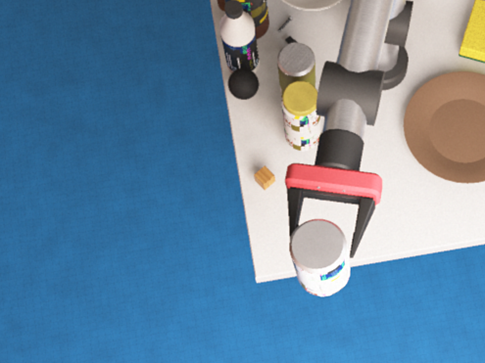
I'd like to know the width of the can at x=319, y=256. 6.9 cm.
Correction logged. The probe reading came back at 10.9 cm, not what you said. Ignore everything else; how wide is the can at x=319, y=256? 10.9 cm.
